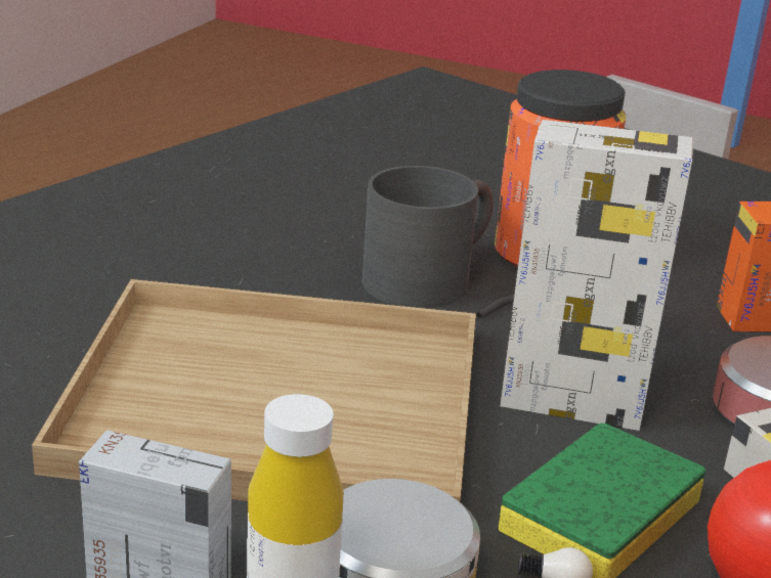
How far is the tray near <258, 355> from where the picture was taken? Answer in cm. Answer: about 88 centimetres
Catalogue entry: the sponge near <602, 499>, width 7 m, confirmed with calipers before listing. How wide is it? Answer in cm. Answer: Roughly 7 centimetres. The 7 m figure must have the wrong number or unit.
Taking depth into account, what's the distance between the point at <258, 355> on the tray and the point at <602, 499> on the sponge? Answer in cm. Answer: about 27 centimetres
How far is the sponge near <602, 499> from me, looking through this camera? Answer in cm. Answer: about 71 centimetres
